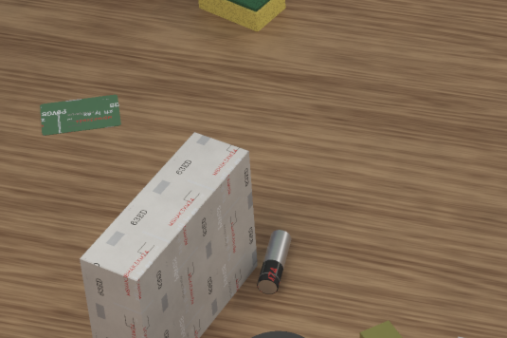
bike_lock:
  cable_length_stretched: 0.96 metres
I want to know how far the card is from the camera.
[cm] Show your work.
True span ≈ 8.6 cm
Endpoints: (41, 120), (119, 109)
Span in pixels = sqrt((119 - 41)^2 + (120 - 109)^2) = 79 px
Focal length ≈ 1790 px
Depth = focal length * true span / span in pixels = 1790 * 8.6 / 79 = 194.9 cm
